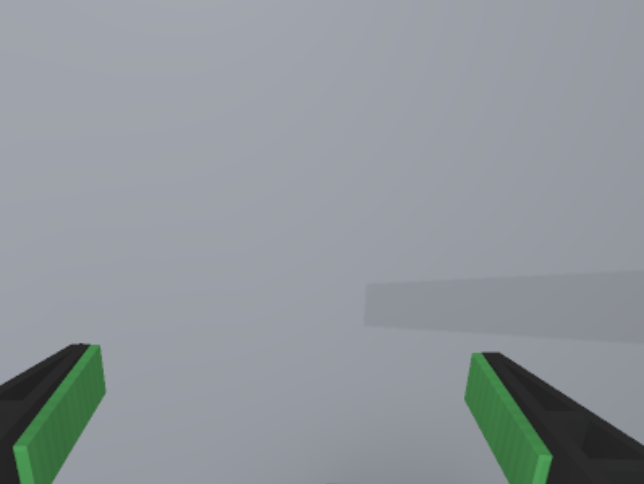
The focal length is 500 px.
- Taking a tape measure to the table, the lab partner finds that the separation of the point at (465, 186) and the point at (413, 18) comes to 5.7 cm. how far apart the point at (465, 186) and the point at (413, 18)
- 5.7 cm
